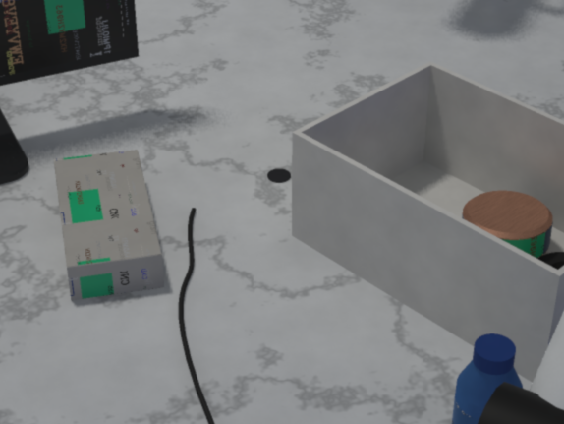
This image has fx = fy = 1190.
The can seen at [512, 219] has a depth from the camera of 111 centimetres.
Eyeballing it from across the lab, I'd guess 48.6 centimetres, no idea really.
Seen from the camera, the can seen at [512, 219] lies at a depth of 111 centimetres.
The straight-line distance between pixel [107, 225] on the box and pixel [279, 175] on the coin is 21.8 centimetres.
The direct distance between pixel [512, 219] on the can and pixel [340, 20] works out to 54.1 centimetres.
